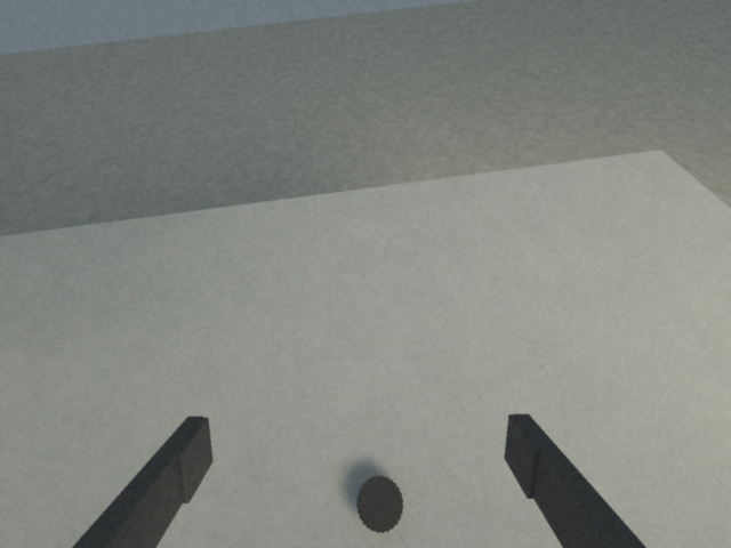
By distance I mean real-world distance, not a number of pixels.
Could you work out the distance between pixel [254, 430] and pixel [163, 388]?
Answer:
11.1 cm.
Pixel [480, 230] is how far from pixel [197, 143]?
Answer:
237.4 cm.
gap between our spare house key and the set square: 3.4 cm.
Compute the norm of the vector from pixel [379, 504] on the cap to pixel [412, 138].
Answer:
215.9 cm.
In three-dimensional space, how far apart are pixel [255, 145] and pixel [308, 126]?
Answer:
40.1 cm.
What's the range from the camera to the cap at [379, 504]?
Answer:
25.6 cm.
